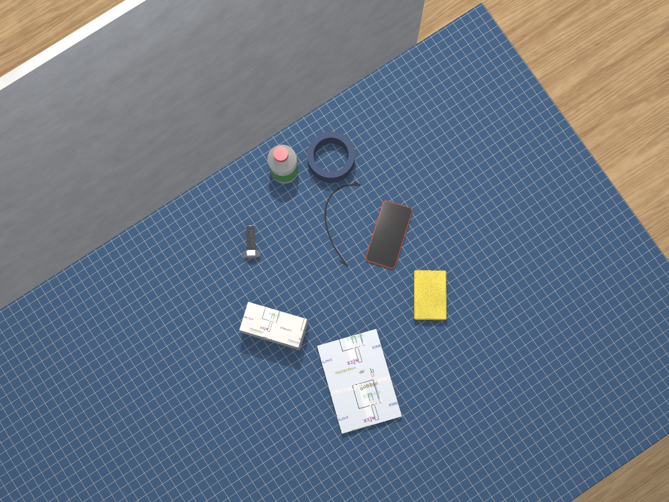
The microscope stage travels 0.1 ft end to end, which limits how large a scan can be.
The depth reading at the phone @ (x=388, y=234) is 7.6 ft.
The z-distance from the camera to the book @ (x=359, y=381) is 7.4 ft.
